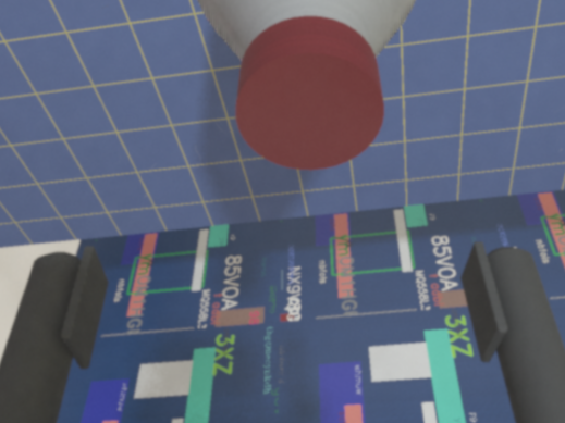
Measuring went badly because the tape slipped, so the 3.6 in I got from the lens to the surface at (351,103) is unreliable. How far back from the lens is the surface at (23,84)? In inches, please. Approximately 13.9 in
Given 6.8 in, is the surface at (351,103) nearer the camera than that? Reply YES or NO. YES
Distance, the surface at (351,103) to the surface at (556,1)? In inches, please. Approximately 9.8 in
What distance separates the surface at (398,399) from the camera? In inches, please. Approximately 23.6 in
